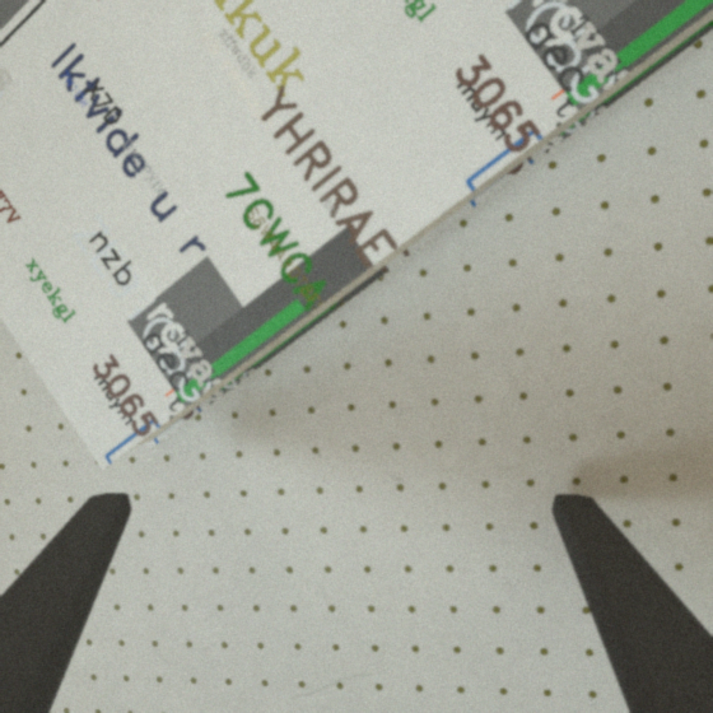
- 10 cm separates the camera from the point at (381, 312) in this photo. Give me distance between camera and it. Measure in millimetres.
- 100 millimetres
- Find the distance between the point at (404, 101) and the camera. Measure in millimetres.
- 82 millimetres
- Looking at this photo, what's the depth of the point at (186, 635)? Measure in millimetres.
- 113 millimetres
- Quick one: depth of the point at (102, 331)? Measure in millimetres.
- 94 millimetres
